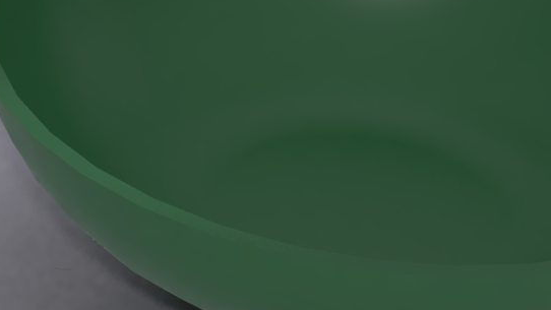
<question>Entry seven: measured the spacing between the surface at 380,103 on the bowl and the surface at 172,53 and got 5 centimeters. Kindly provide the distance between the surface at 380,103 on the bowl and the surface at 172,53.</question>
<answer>The surface at 380,103 on the bowl and the surface at 172,53 are 5 centimeters apart.</answer>
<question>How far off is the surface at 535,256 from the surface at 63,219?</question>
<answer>The vector from the surface at 63,219 to the surface at 535,256 has a length of 10 centimeters.</answer>
